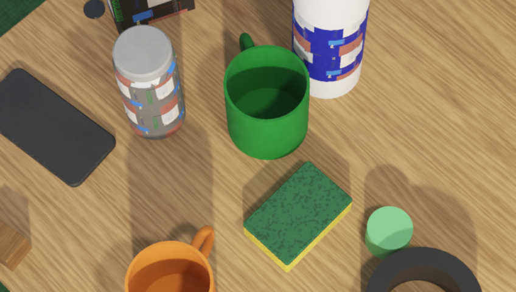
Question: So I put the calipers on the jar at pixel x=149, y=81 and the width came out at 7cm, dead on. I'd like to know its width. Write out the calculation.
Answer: True size = 7.0 cm, as given
Answer: 7.0 cm
